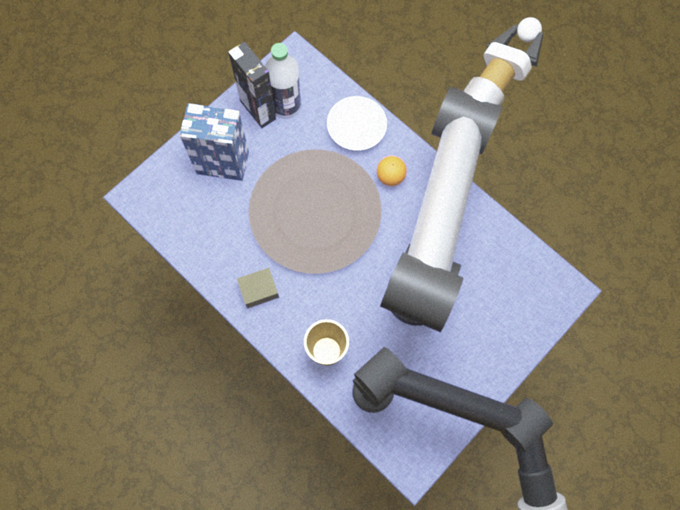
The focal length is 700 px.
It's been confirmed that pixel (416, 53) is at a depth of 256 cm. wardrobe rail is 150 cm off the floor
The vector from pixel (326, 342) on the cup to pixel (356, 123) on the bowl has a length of 47 cm.
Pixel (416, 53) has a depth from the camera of 256 cm.
